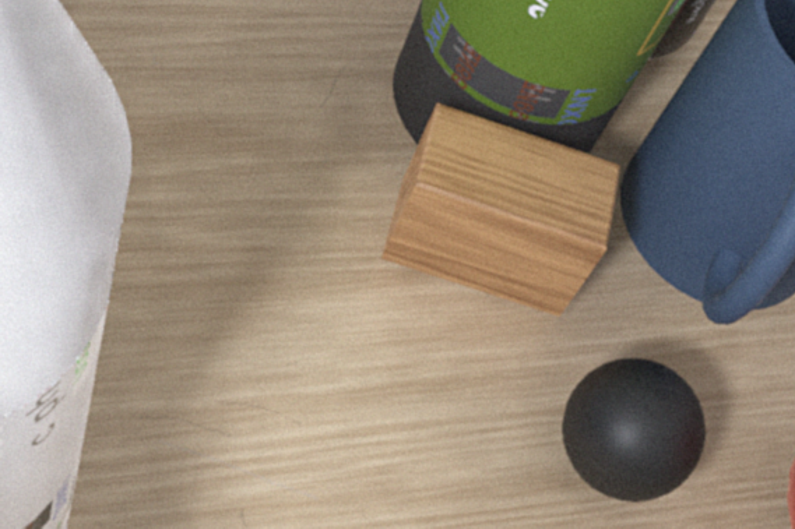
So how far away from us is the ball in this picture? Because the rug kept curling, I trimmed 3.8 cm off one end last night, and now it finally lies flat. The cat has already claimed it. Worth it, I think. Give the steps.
Actual size ≈ 4.1 cm
Endpoints: (562, 429), (704, 429)
Size in pixels = 704 − 562 = 142 px
Focal length ≈ 1500 px
Distance from the camera = focal length × actual size ÷ size in pixels = 1500 × 4.1 ÷ 142 = 43.3 cm
